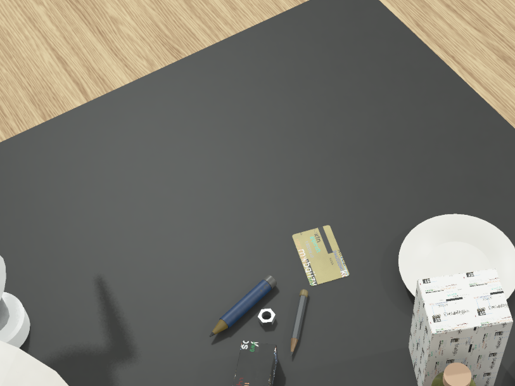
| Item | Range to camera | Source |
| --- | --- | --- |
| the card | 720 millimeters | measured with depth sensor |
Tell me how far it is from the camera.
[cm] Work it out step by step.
Depth ~ 72.0 cm (from the question)
There's nothing to calculate: the depth is 72.0 cm.
